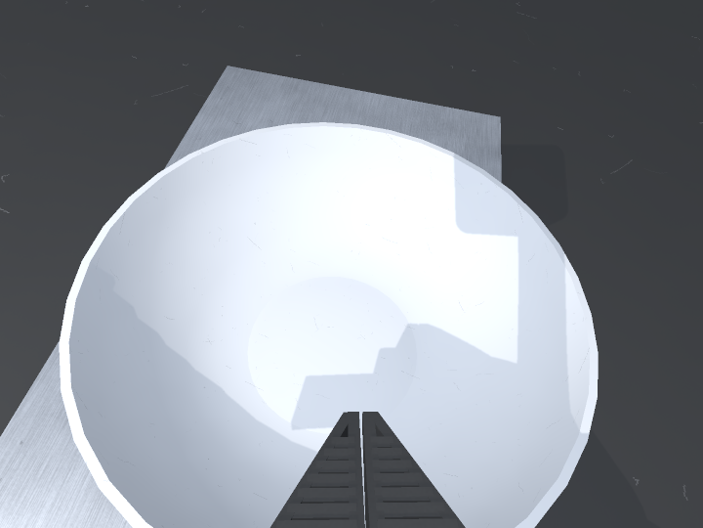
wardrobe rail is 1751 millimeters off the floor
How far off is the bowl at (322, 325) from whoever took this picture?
222 millimeters
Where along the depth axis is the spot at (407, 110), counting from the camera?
332 millimeters
